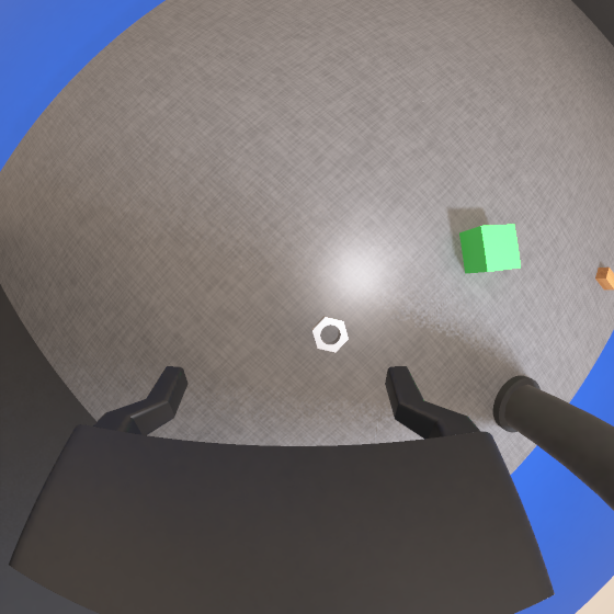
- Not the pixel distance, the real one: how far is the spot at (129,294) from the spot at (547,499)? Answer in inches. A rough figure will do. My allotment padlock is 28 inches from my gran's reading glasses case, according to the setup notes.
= 79
